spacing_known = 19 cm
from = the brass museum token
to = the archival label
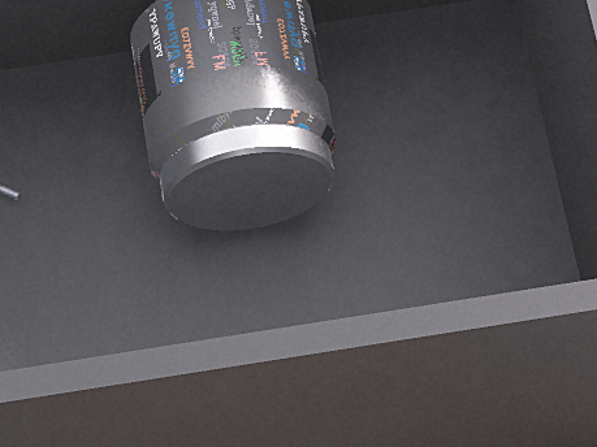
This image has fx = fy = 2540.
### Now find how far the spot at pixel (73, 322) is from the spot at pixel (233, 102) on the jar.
That's roughly 13.6 cm.

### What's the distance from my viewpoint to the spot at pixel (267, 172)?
The camera is 116 cm from the spot at pixel (267, 172).

